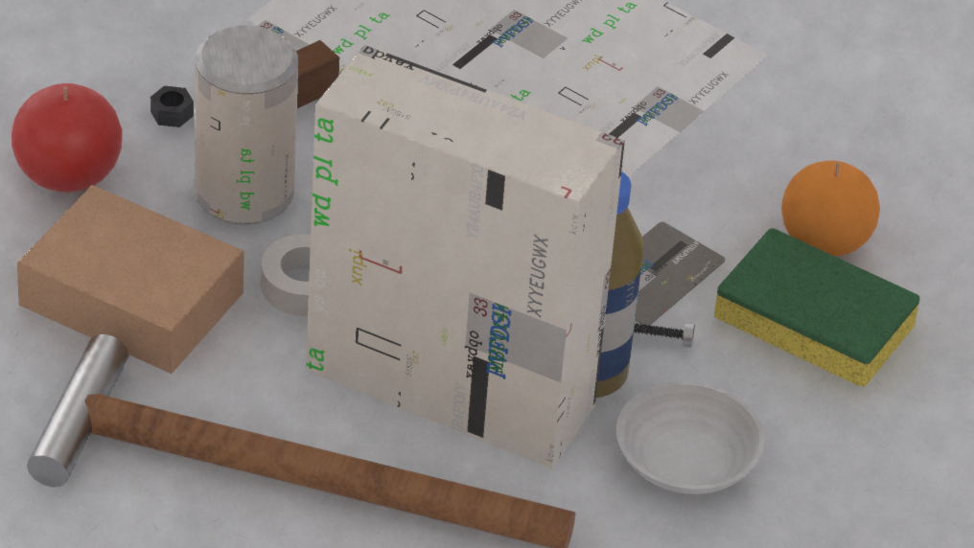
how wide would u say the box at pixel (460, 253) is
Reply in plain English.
The true width of the box at pixel (460, 253) is 0.19 metres.
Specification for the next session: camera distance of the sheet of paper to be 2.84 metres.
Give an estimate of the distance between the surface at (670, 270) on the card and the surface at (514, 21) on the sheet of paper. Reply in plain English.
The segment joining the surface at (670, 270) on the card and the surface at (514, 21) on the sheet of paper has a length of 0.27 metres.
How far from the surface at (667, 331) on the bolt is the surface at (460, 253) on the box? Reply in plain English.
The 3D distance between the surface at (460, 253) on the box and the surface at (667, 331) on the bolt comes to 0.21 metres.
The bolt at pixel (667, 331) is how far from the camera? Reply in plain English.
The bolt at pixel (667, 331) is at a depth of 2.41 metres.
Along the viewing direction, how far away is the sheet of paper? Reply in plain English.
Relative to the camera, the sheet of paper sits at a depth of 2.64 metres.
